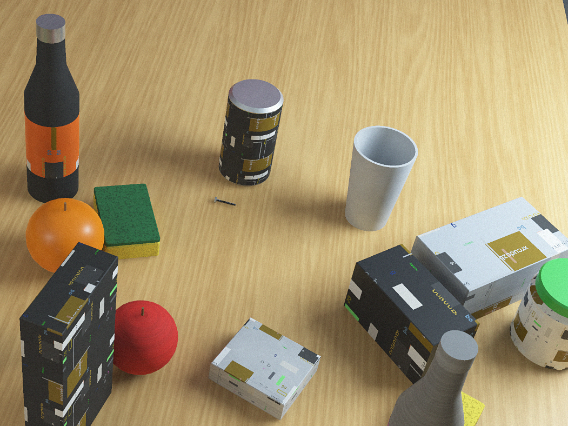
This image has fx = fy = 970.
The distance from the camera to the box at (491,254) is 109 centimetres.
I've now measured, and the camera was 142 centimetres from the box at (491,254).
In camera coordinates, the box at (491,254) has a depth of 142 centimetres.
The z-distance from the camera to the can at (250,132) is 149 centimetres.
